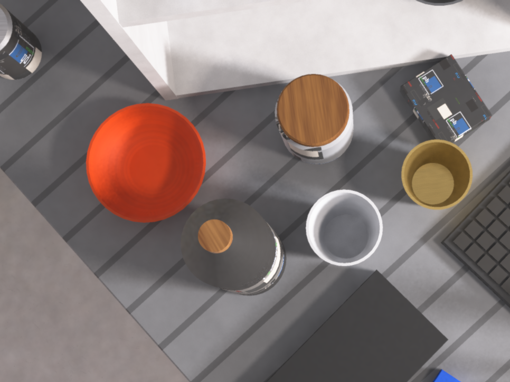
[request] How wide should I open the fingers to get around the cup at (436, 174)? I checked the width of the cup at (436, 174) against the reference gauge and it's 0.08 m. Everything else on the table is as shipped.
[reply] No need to estimate: it's 0.08 m.
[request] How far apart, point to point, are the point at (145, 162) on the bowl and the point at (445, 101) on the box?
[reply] Straight line: 0.37 m.
